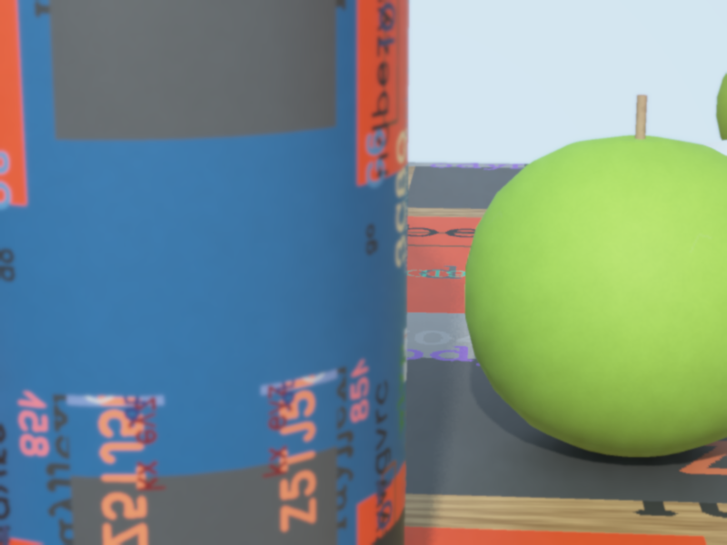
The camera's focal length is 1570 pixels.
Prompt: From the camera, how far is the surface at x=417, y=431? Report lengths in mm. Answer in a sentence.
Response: It's roughly 394 mm from the lens.

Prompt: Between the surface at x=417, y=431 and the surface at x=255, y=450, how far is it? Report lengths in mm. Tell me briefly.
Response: Estimated: 189 mm.

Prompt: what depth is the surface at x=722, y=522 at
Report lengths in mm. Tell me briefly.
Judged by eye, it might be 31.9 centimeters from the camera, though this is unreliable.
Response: Maybe 337 mm.

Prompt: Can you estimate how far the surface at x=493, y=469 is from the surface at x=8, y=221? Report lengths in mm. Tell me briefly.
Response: ~193 mm

